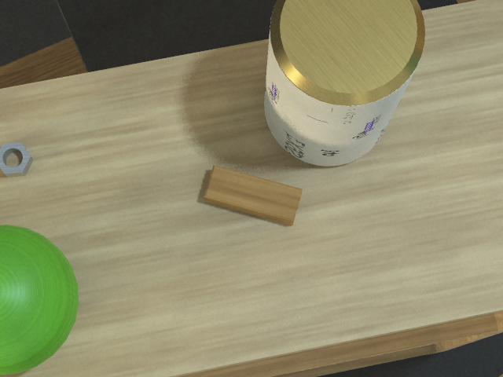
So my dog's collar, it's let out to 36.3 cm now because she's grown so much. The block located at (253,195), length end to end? 4.7 cm
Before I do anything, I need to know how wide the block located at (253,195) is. 1.9 cm
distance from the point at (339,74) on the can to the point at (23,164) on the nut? 19 cm
